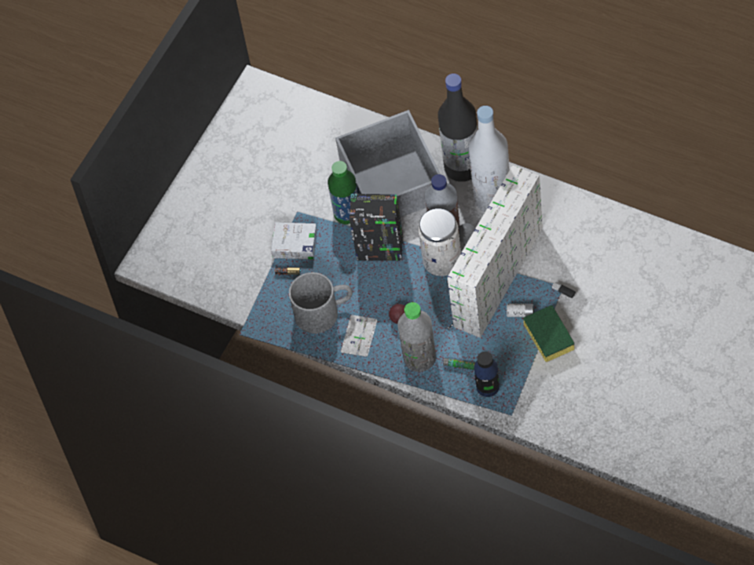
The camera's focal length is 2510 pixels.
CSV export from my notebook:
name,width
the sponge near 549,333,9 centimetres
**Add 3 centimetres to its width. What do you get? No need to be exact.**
12 centimetres

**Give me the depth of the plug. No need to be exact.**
667 centimetres

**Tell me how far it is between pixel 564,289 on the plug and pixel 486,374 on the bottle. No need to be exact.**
38 centimetres

